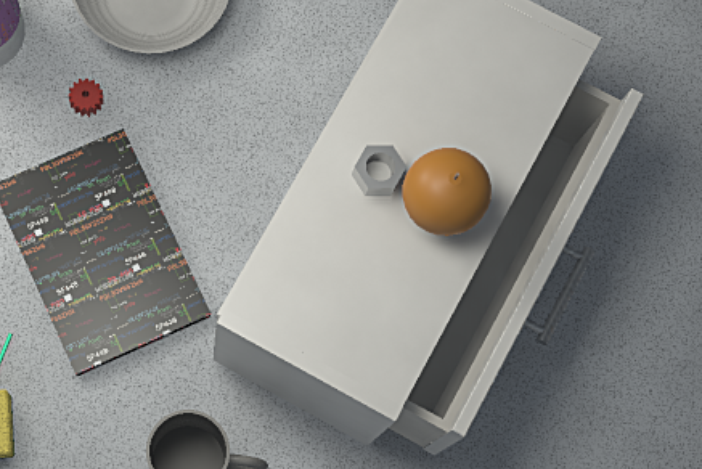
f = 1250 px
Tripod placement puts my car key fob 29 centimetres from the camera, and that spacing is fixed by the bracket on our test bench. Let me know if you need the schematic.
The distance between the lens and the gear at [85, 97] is 126 centimetres.
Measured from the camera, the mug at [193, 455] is 116 centimetres away.
